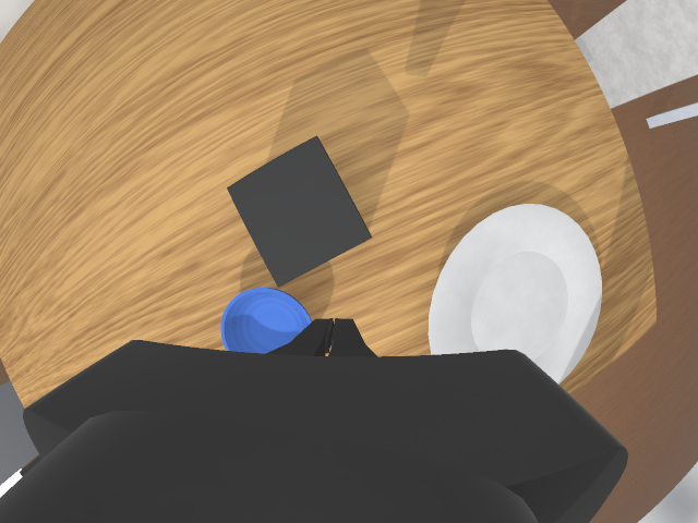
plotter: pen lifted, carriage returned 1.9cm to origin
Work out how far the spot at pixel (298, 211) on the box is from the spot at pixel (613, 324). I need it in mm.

371 millimetres.

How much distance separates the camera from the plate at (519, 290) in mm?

248 millimetres.

